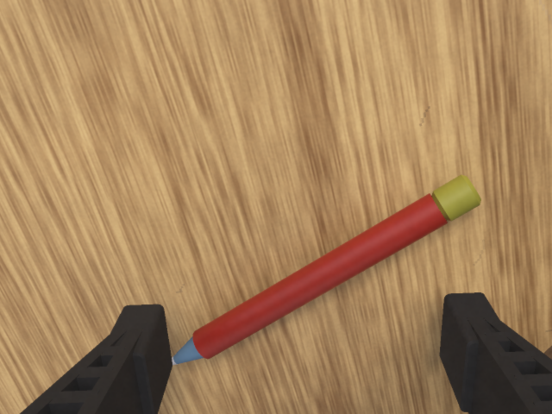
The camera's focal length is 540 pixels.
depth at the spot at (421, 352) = 16.3 centimeters
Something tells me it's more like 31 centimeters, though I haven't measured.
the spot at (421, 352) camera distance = 16.3 centimeters
